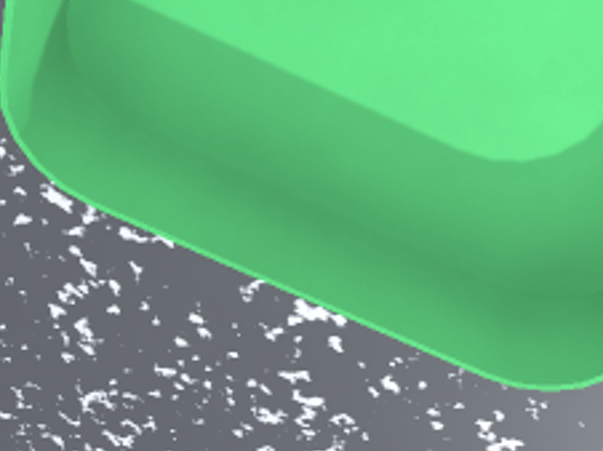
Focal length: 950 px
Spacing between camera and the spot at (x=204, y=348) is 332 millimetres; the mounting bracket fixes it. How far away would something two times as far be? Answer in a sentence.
That would be 664 millimetres.

